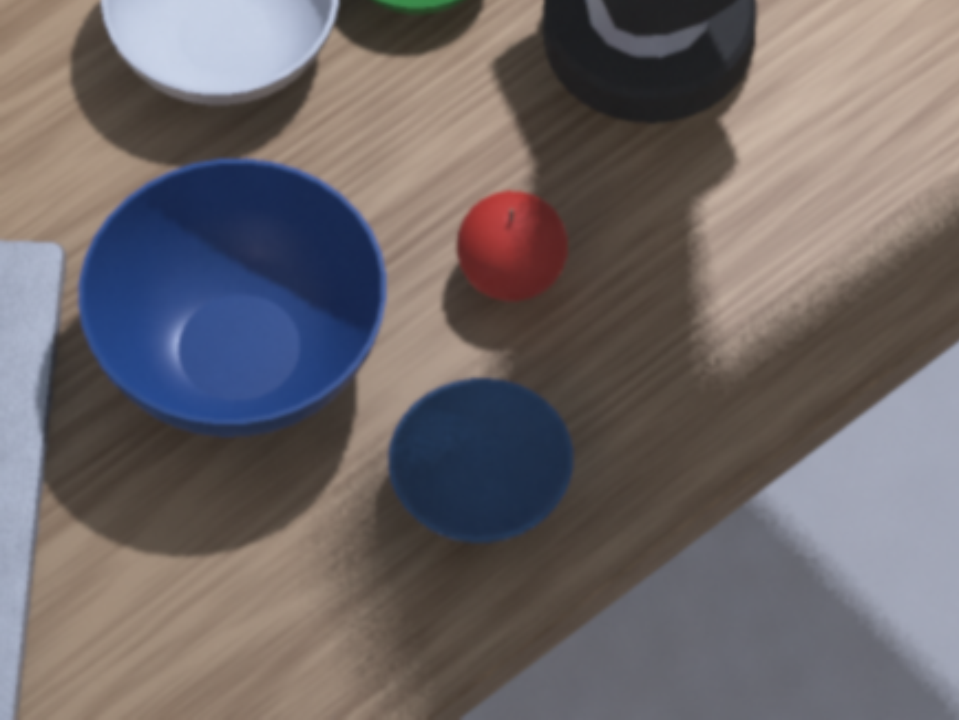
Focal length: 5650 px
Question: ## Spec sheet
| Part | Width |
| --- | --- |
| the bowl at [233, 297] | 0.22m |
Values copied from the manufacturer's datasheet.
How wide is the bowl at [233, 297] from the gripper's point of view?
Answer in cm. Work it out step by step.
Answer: Actual size ≈ 22.0 cm, as given
So the width is 22.0 cm.
